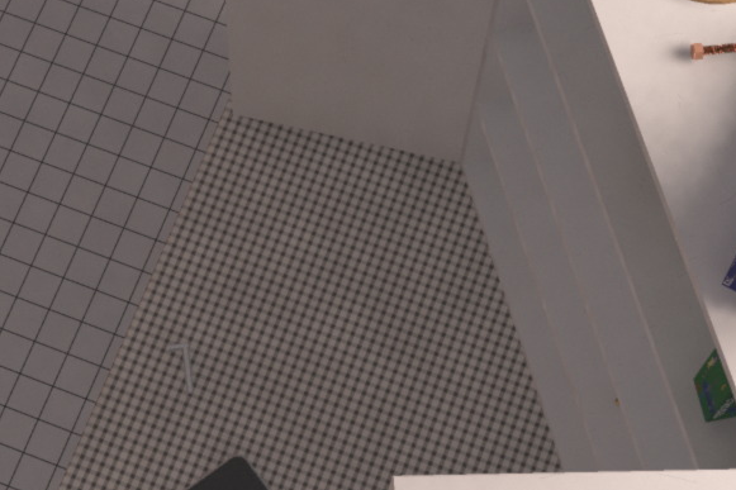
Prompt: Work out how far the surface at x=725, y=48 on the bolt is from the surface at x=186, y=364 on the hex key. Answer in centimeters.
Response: 65.2

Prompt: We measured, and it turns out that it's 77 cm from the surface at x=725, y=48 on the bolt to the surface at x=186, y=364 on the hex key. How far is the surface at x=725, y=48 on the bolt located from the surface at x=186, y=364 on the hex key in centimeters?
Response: 77

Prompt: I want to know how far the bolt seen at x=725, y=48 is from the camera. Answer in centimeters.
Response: 140.8

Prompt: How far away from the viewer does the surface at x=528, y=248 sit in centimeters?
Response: 187.2

